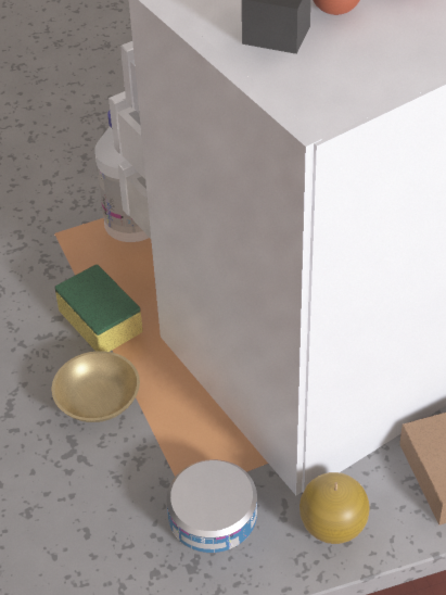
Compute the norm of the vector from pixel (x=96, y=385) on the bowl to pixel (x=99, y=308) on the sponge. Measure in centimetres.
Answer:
8.4
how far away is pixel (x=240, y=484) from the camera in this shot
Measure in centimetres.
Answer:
114.8
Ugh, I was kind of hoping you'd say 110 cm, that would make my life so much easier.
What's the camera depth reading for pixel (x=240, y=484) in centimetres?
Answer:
114.8
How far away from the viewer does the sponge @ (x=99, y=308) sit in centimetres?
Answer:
129.6
